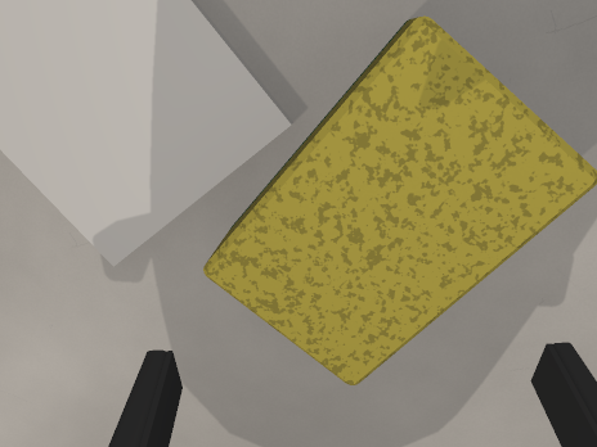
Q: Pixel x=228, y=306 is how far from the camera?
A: Approximately 18.8 centimetres.
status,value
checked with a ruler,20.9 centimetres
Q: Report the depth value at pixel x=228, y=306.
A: The stated value is 20.9 centimetres.
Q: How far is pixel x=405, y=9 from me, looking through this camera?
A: The camera is 15 centimetres from pixel x=405, y=9.
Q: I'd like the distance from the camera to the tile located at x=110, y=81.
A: Depth: 17 centimetres.
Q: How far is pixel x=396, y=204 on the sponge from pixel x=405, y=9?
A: Straight line: 6.8 centimetres.
